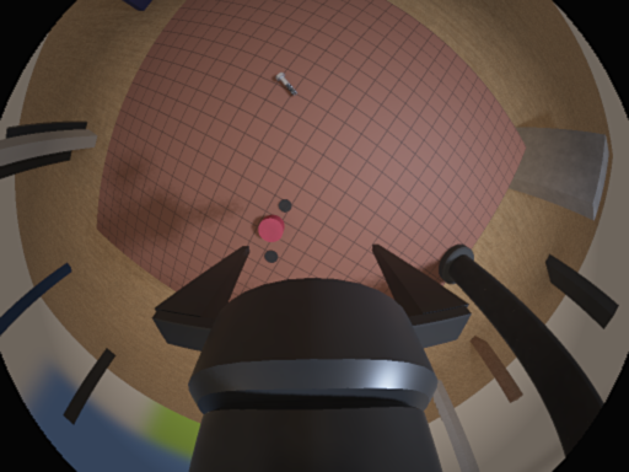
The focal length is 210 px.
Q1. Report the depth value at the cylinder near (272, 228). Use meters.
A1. 0.316

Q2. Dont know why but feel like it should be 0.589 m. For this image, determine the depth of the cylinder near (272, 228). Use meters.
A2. 0.316

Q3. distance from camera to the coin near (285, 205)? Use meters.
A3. 0.325

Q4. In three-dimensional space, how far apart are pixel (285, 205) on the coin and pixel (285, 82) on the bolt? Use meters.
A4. 0.193

